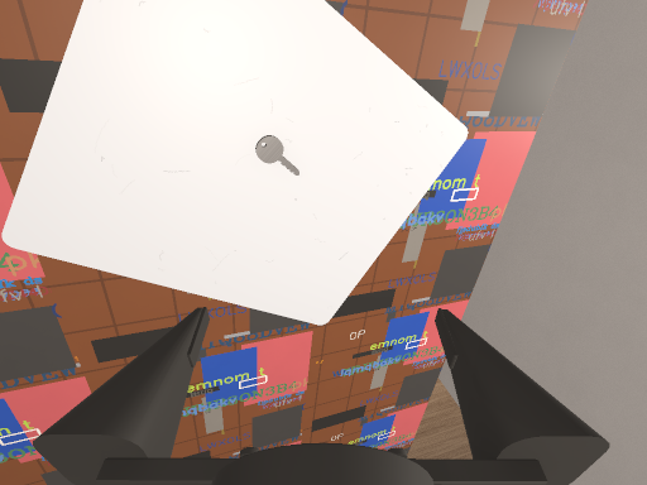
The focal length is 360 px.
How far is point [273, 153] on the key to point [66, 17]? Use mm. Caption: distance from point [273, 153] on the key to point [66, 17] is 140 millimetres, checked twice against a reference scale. 140 millimetres
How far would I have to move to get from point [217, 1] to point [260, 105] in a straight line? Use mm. 64 millimetres
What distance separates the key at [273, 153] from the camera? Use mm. 276 millimetres
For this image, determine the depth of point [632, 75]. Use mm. 468 millimetres
